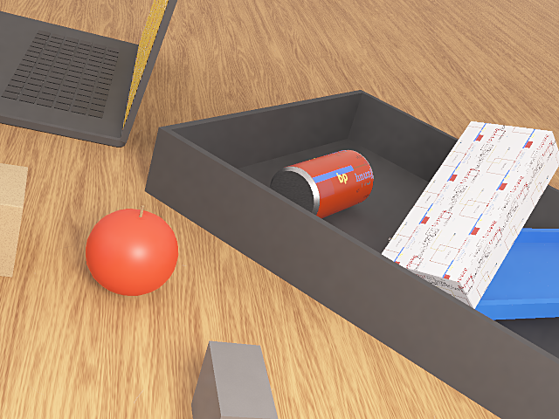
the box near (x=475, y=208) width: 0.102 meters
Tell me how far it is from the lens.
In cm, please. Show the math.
True size ≈ 10.2 cm (your figure)
Opposite edges: (435, 174), (523, 226)
Size in pixels = √((523 − 435)² + (226 − 174)²) = 102 px
Focal length ≈ 840 px
Distance = focal length × true size / size in pixels = 840 × 10.2 / 102 = 84.0 cm
